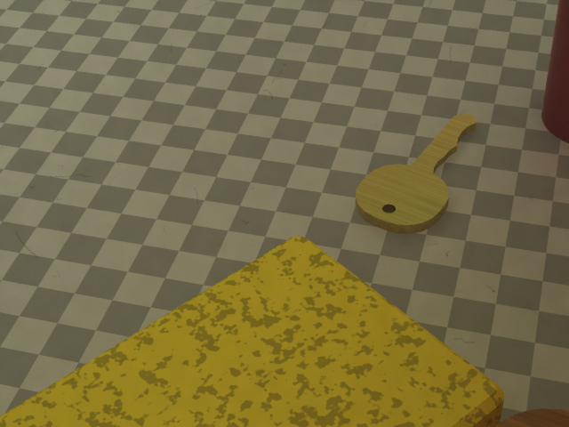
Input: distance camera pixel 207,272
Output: 0.293 m
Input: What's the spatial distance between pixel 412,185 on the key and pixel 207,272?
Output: 0.069 m
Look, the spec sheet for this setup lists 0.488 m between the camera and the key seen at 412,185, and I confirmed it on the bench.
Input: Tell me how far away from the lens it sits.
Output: 0.488 m
